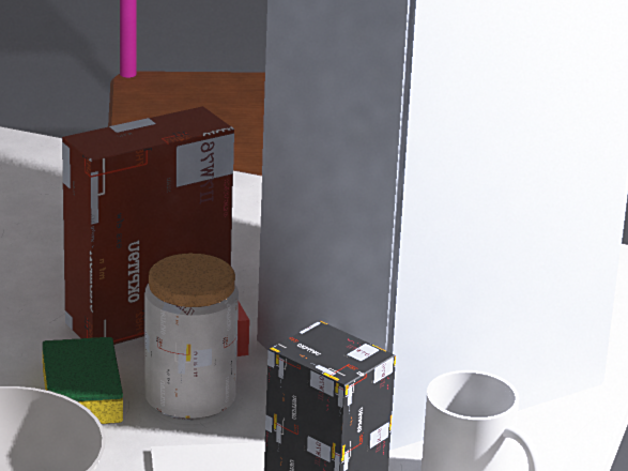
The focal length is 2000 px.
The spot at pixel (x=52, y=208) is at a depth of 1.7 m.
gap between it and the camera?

1.7 m

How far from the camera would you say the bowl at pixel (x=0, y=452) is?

1.36 m

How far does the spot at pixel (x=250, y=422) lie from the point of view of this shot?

1.42 m

